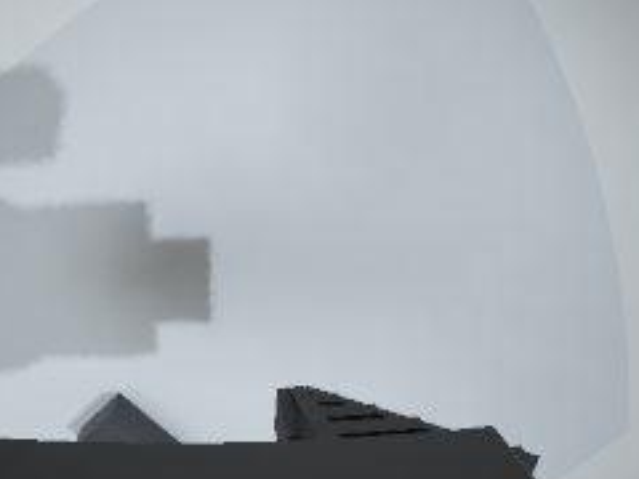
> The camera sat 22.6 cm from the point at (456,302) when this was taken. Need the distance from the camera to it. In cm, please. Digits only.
22.6
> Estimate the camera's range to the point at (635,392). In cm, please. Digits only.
27.9
